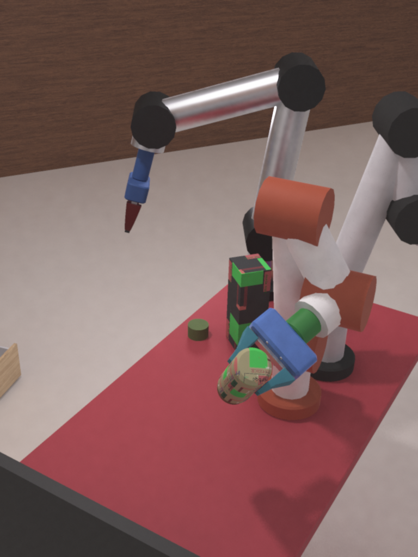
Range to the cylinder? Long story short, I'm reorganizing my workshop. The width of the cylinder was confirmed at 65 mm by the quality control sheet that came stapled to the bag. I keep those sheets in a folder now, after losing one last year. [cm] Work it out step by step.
True size ≈ 6.5 cm (as stated)
Endpoints: (188, 329), (208, 329)
Size in pixels = 208 − 188 = 20 px
Focal length ≈ 730 px
Distance = focal length × true size ÷ size in pixels = 730 × 6.5 ÷ 20 = 237.2 cm
